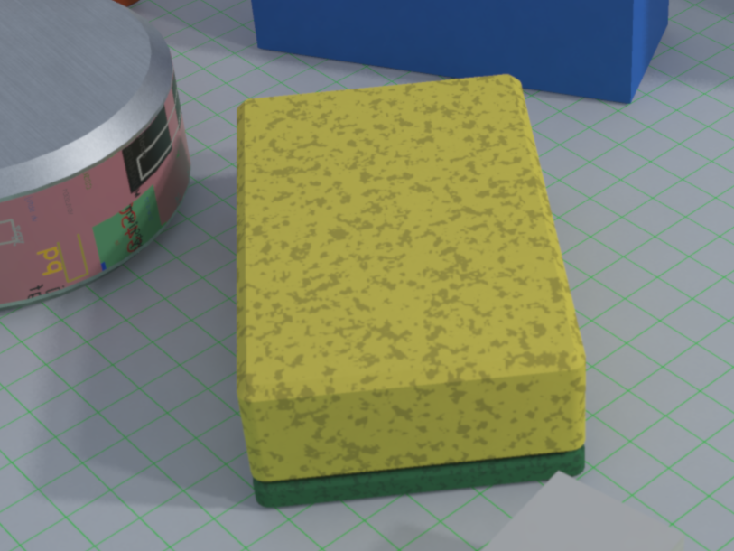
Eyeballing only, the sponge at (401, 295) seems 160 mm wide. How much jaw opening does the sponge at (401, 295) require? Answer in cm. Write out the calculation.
Depth ≈ 30.5 cm
Edge pixels: (237, 305), (565, 272)
Span in the image = sqrt((565 - 237)^2 + (305 - 272)^2) = 330 px
Focal length ≈ 1670 px
Actual span = depth * span in the image / focal length = 30.5 * 330 / 1670 = 6.0 cm
